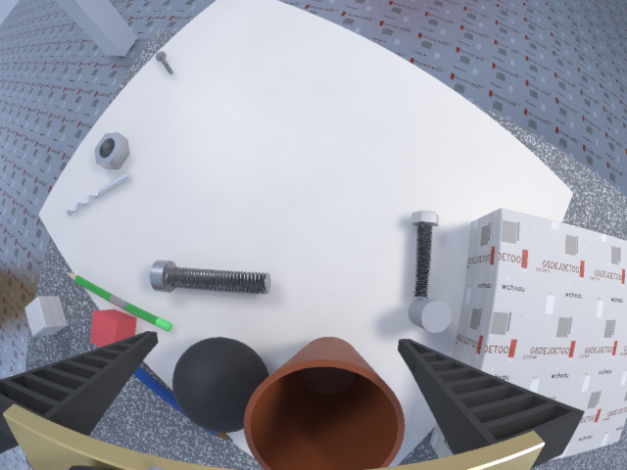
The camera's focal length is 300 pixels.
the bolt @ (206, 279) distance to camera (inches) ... 8.1
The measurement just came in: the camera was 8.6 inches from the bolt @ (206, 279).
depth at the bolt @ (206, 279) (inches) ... 8.6
